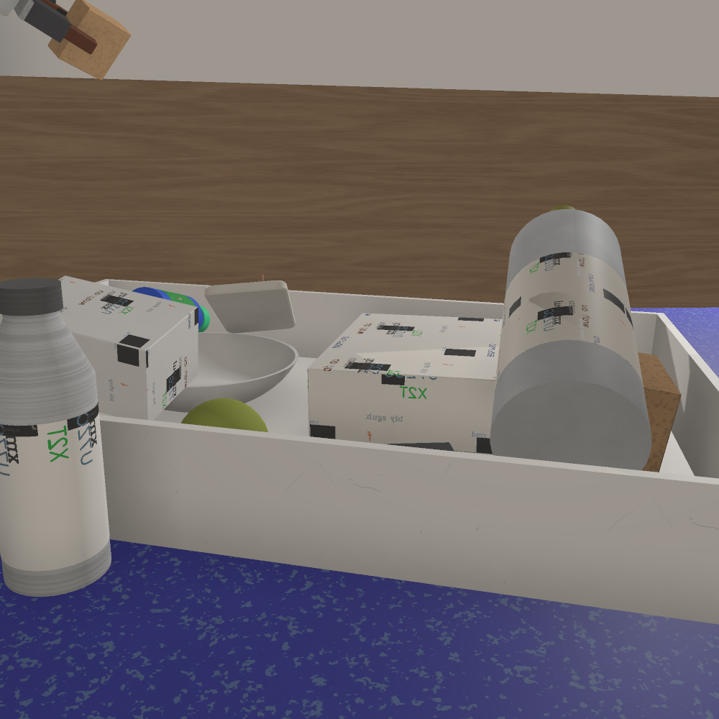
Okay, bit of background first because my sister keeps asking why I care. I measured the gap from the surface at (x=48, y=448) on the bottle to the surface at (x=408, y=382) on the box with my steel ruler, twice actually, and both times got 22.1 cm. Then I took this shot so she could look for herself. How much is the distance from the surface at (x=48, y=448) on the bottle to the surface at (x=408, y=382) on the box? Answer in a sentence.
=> A straight line from the surface at (x=48, y=448) on the bottle to the surface at (x=408, y=382) on the box would be 22.1 cm long.
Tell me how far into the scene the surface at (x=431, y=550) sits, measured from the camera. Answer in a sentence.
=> The surface at (x=431, y=550) is at a depth of 32 cm.
